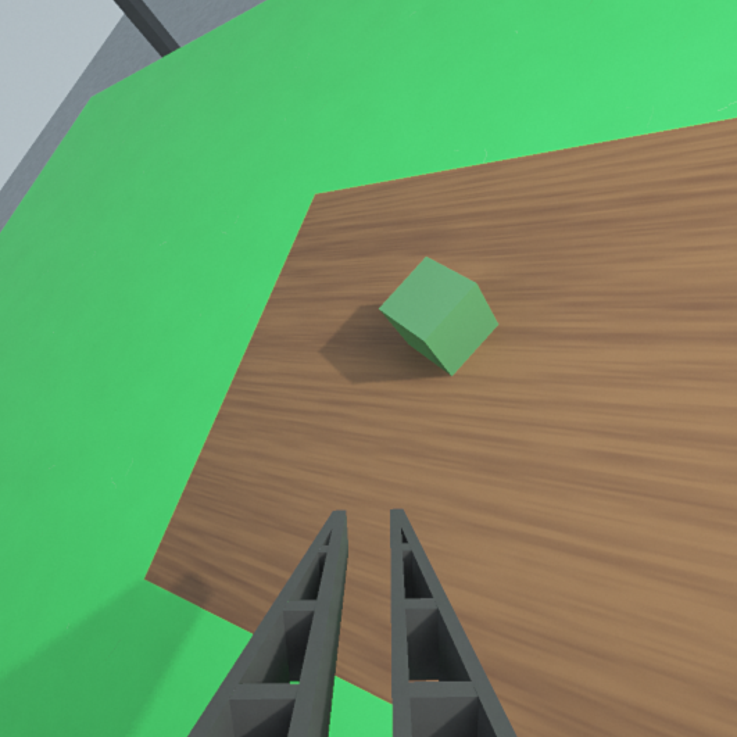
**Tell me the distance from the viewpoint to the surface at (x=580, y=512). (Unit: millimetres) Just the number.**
247

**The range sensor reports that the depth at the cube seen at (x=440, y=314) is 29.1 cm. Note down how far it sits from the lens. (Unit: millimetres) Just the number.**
291

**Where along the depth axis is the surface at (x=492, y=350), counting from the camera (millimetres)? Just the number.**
316

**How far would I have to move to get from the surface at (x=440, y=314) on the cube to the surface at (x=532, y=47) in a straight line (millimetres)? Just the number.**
314

